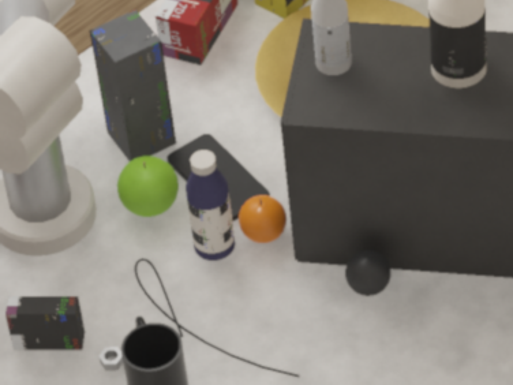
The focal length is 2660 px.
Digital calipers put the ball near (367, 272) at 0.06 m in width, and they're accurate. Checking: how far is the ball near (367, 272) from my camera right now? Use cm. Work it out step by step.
Actual span = 6.0 cm (given)
Opposite edges: (352, 288), (384, 256)
Span in the image = √((384 - 352)² + (288 - 256)²) = 45 px
Distance from the camera = focal length × actual span / span in the image = 2660 × 6.0 / 45 = 354.7 cm
